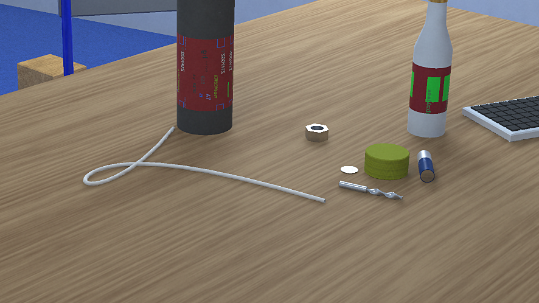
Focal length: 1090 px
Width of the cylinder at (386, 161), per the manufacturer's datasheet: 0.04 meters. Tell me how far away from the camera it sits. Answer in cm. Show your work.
Physical size = 4.0 cm (from the question)
Opposite edges: (364, 160), (408, 163)
Size in the image = √((408 - 364)² + (163 - 160)²) = 44 px
Depth = focal length × physical size / size in the image = 1090 × 4.0 / 44 = 99.1 cm
